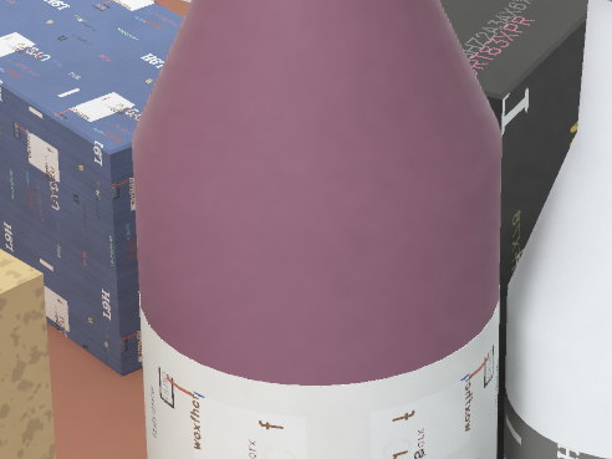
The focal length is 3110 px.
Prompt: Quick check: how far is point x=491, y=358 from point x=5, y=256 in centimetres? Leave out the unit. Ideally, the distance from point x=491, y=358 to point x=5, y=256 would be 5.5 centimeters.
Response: 10.4

